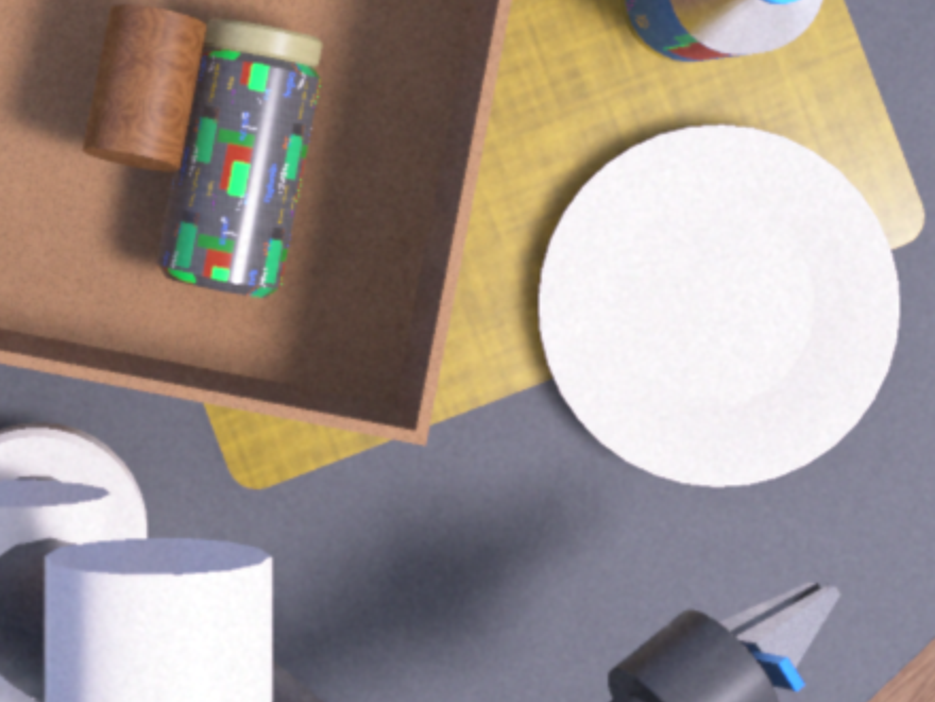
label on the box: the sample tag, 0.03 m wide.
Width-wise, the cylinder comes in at 0.05 m.
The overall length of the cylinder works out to 0.08 m.
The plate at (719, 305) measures 0.19 m across.
